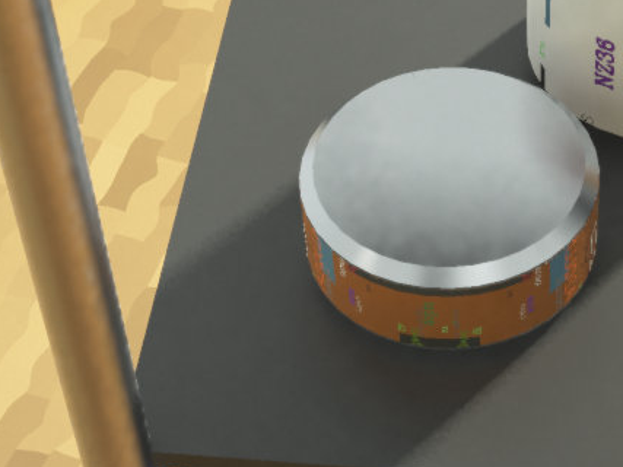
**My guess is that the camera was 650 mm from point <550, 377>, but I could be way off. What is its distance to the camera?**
Point <550, 377> sits 602 mm from the camera.

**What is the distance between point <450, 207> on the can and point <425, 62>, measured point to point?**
Measured point to point, point <450, 207> on the can and point <425, 62> are 101 mm apart.

